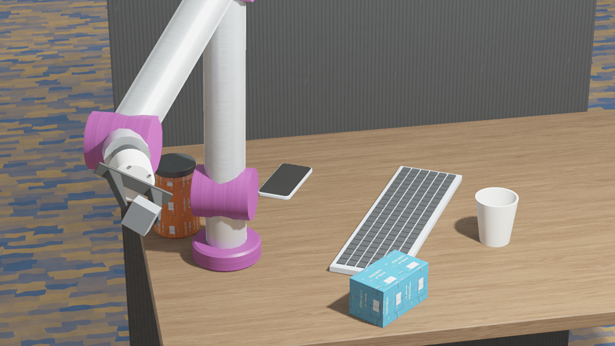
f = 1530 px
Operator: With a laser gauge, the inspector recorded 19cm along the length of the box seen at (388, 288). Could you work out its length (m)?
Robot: 0.19
